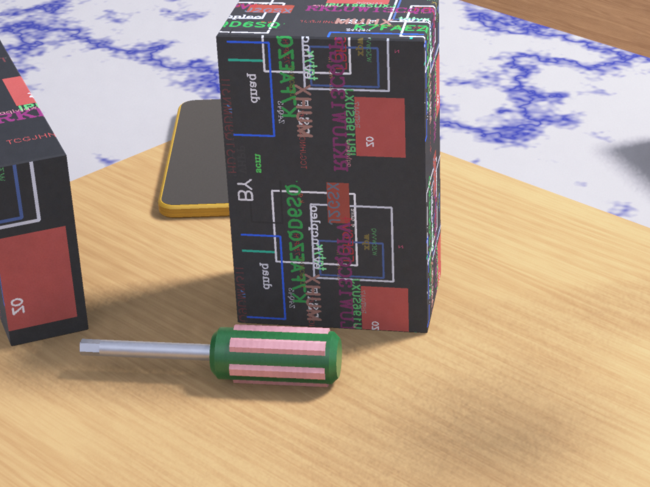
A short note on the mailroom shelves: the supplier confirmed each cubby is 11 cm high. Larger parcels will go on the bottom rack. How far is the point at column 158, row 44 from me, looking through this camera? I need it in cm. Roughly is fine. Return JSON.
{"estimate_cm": 115}

